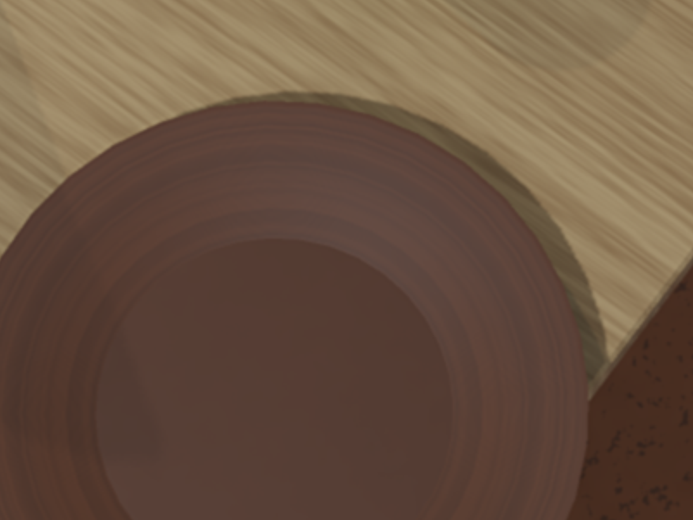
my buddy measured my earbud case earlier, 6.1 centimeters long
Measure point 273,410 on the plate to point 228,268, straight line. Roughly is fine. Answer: Around 6 centimeters, point to point.
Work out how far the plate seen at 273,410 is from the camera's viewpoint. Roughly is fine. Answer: It's about 113 centimeters away.
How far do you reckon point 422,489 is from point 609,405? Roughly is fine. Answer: The distance is about 73 centimeters.
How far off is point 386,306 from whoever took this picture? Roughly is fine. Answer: Roughly 114 centimeters.
